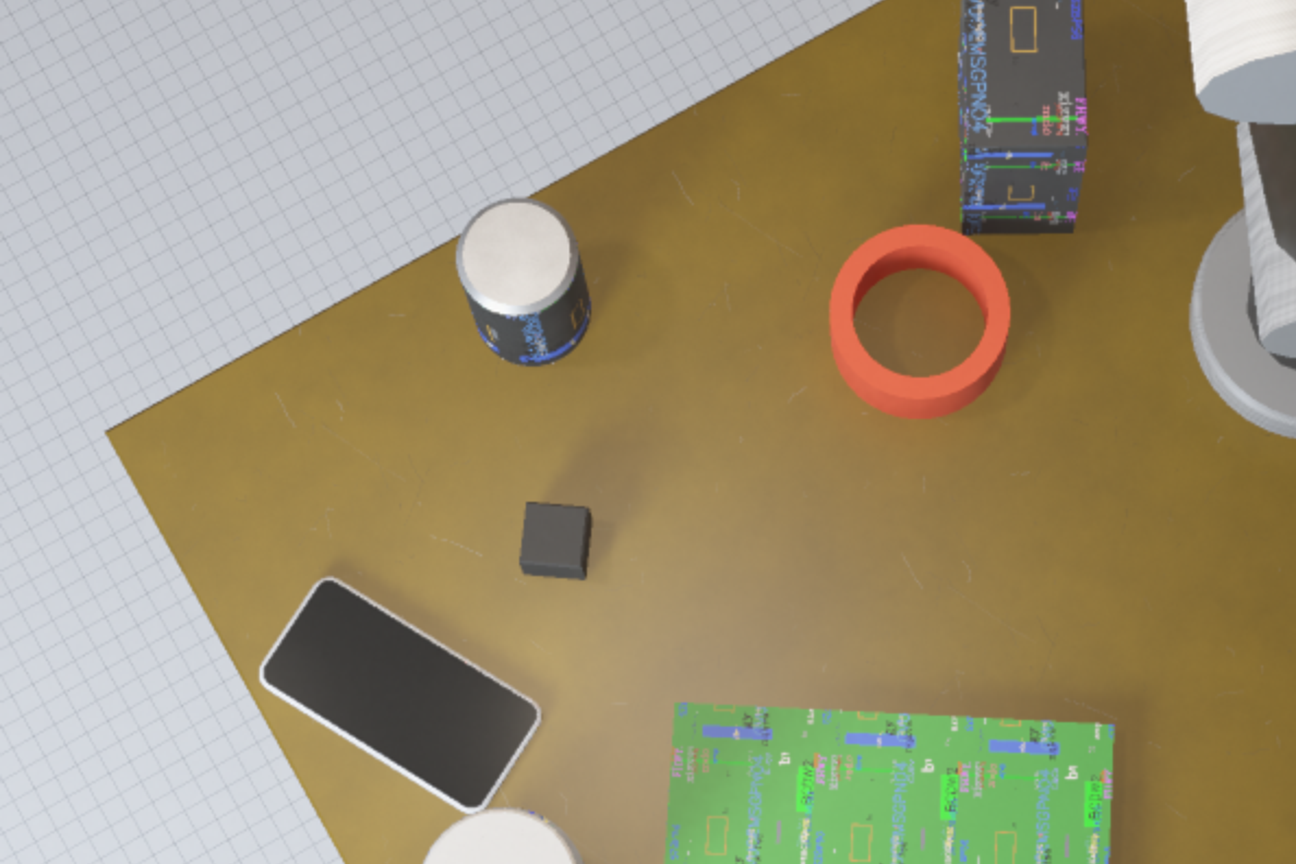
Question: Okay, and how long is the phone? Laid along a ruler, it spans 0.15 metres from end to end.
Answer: 0.15 metres.

